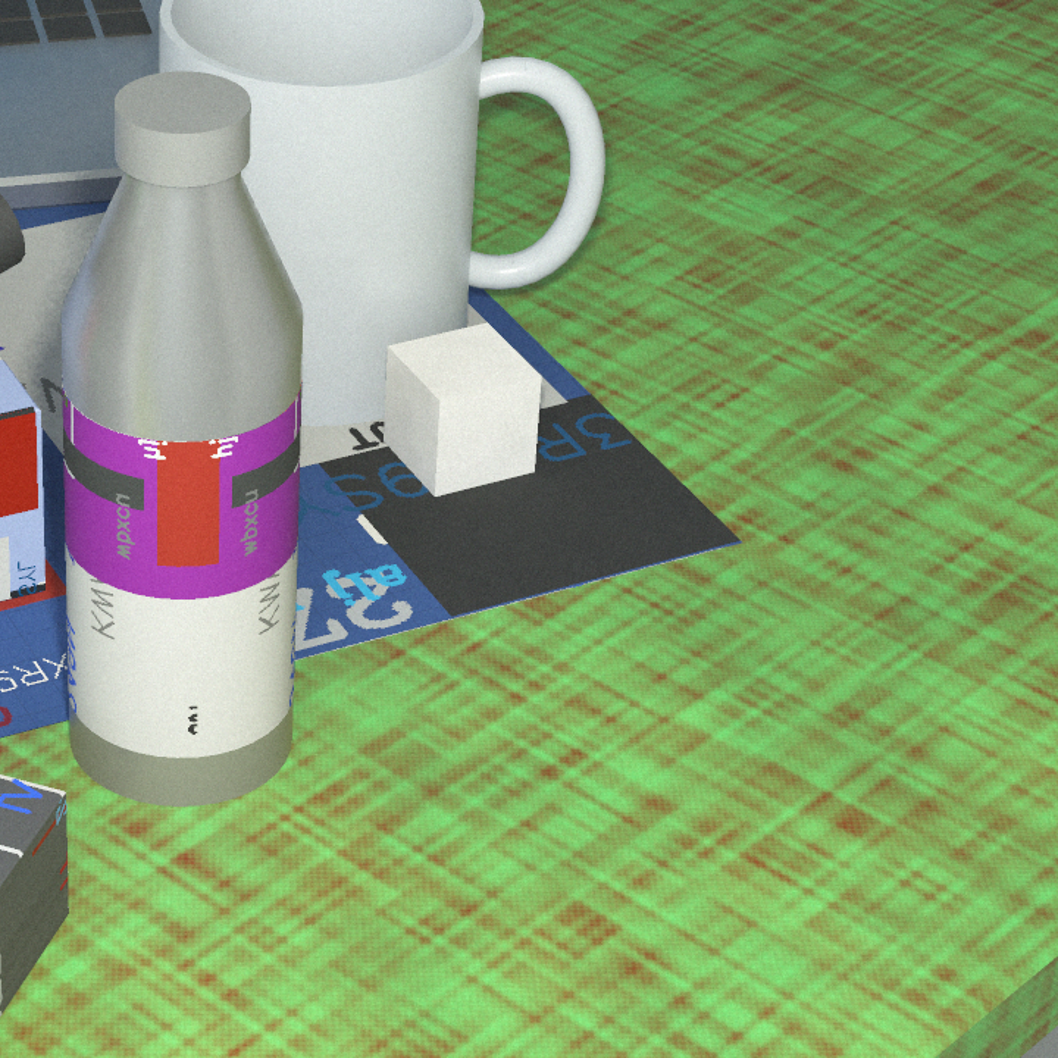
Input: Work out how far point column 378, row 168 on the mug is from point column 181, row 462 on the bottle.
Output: approx 183 millimeters
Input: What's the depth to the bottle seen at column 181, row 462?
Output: 766 millimeters, roughly.
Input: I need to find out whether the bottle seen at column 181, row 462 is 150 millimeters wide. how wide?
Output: I'd put it at 54 millimeters.
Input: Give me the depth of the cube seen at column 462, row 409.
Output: About 920 millimeters from the camera.
